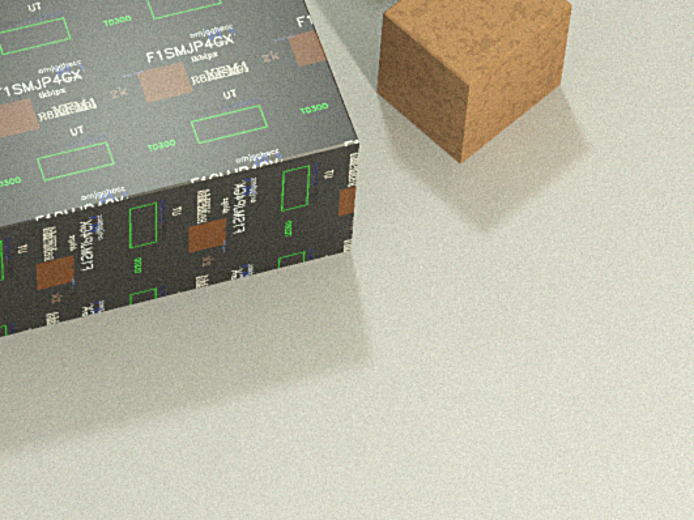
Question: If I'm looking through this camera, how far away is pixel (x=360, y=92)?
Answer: Around 1.74m.

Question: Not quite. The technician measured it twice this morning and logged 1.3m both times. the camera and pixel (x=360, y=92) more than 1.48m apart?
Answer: No.

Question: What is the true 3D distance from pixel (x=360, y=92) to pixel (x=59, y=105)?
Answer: Around 0.12m.

